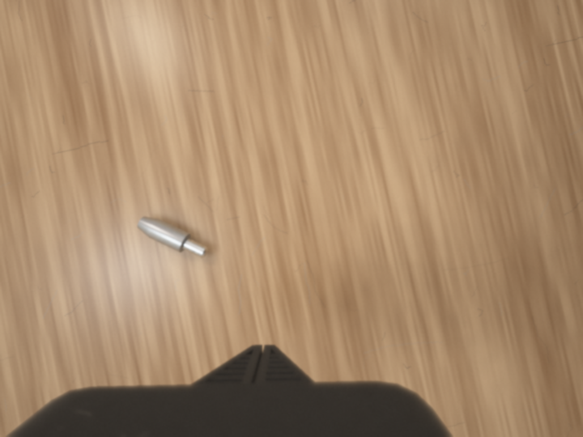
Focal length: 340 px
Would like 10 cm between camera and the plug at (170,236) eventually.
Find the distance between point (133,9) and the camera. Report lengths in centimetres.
Roughly 16.8 cm.
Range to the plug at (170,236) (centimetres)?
Roughly 15.5 cm.
